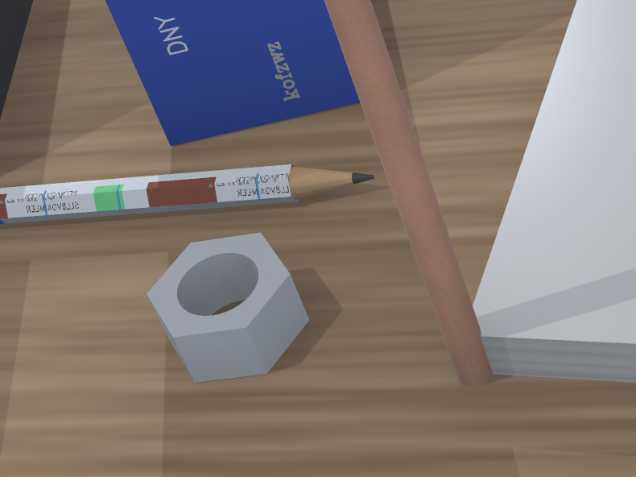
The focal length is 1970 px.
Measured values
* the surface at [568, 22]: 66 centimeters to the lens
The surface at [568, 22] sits 66 centimeters from the camera.
